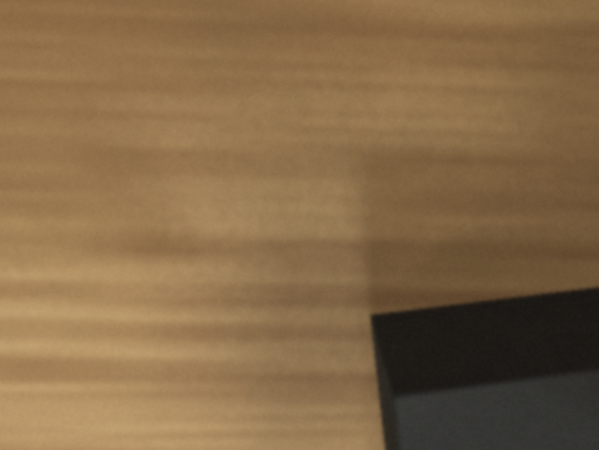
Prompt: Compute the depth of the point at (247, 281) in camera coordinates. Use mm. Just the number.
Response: 184

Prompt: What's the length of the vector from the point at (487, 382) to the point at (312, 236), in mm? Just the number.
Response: 54

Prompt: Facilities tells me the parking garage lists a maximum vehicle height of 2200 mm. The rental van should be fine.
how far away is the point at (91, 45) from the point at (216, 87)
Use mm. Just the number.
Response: 21

